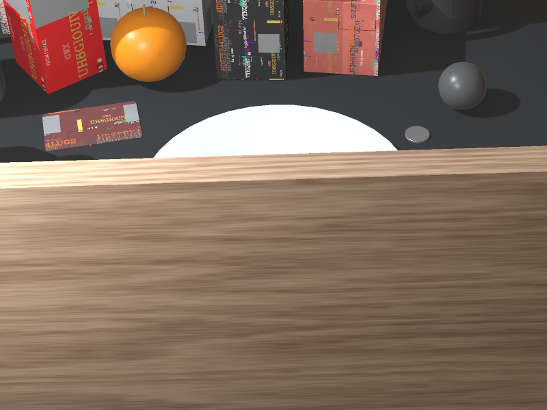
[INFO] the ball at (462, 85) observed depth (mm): 1046
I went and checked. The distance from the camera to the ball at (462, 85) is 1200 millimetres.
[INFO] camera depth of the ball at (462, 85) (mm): 1200
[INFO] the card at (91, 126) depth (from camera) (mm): 1231
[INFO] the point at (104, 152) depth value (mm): 1201
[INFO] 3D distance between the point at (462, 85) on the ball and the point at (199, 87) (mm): 281
